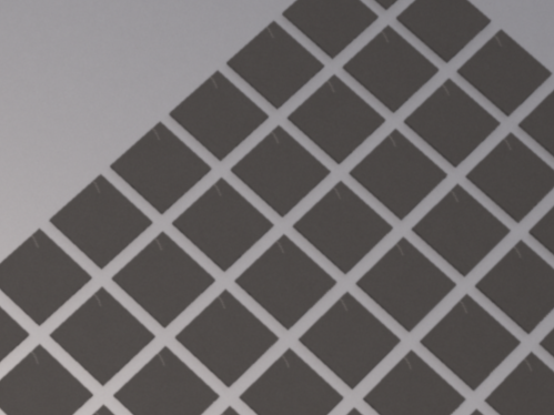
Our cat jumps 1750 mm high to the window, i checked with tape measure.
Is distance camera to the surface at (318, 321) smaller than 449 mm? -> no
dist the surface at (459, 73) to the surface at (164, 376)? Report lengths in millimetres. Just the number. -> 103
